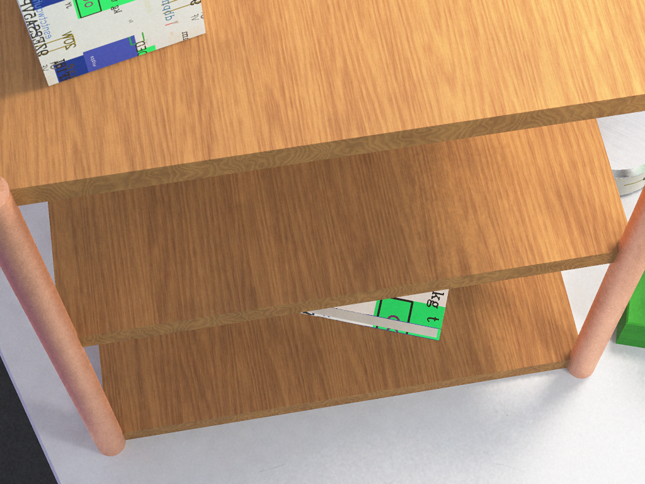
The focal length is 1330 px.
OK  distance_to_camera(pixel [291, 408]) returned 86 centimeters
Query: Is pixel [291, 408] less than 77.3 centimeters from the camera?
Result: no
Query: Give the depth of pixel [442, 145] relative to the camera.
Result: 75 centimeters
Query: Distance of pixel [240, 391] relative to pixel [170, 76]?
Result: 32.9 centimeters
